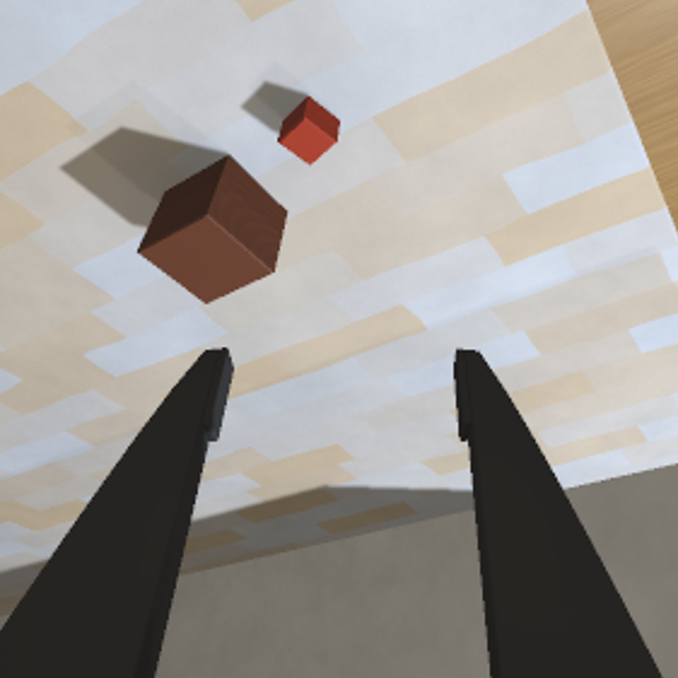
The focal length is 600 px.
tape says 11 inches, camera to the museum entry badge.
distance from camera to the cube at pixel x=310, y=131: 9 inches
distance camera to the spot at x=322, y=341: 15 inches
